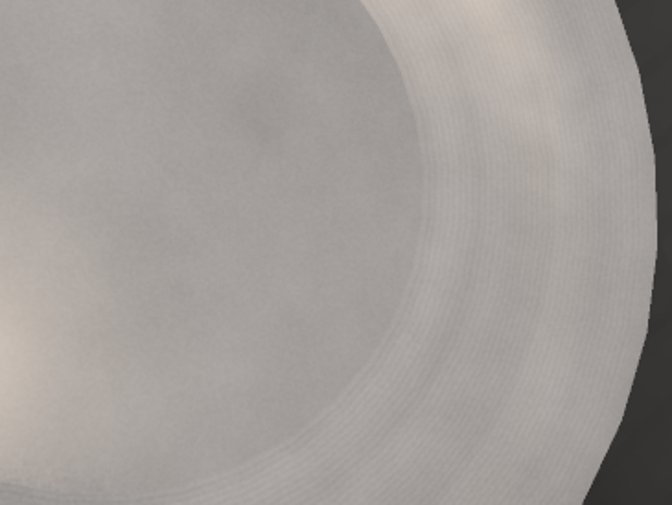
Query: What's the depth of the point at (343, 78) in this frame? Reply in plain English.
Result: About 23.6 cm.
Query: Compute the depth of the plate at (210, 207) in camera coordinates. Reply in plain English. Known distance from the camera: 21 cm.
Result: Based on your figure, 21 cm.
